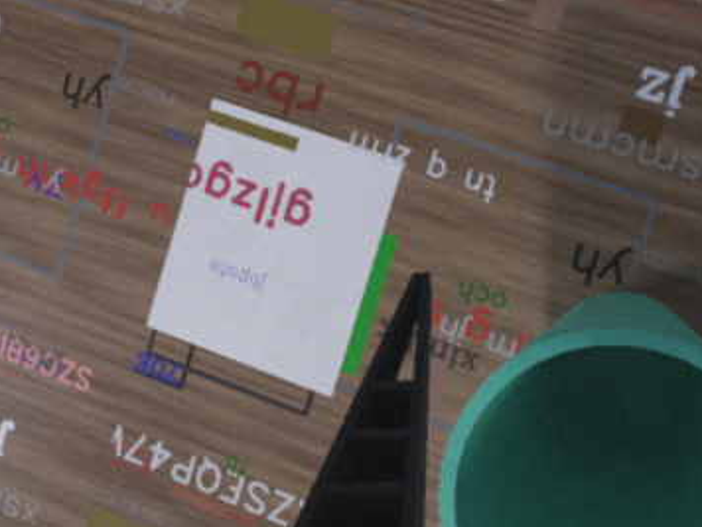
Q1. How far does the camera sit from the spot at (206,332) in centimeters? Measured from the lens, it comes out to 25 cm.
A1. 25 cm.

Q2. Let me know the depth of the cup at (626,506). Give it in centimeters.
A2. 17.9 cm.

